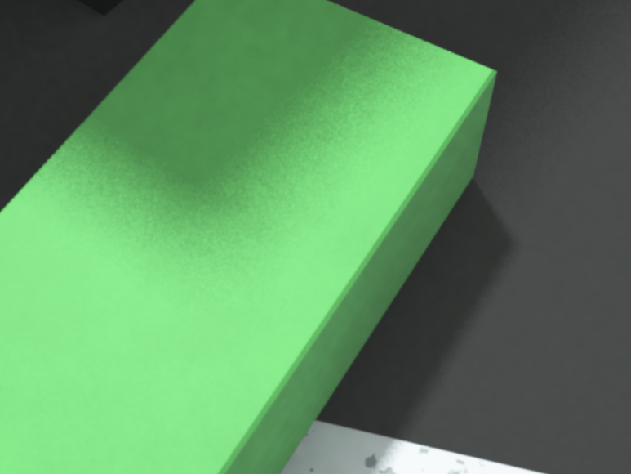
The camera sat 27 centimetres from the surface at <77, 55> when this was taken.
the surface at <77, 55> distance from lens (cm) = 27
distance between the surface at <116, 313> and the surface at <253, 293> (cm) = 2.4
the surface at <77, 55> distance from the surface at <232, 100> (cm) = 7.2
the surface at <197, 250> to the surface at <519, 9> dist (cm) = 12.8
